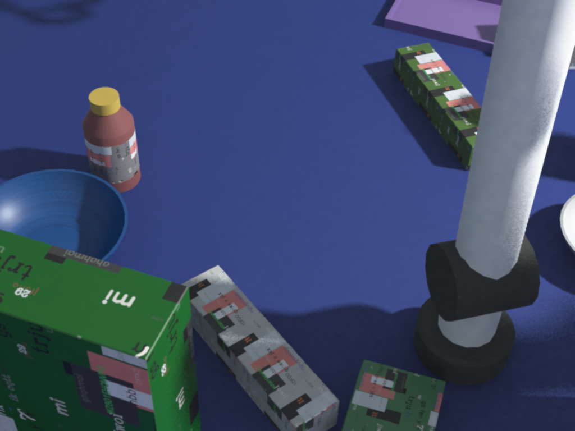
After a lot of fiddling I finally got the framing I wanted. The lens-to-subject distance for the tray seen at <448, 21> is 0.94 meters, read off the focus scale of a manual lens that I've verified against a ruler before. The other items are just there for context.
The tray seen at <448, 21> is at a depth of 0.94 meters.
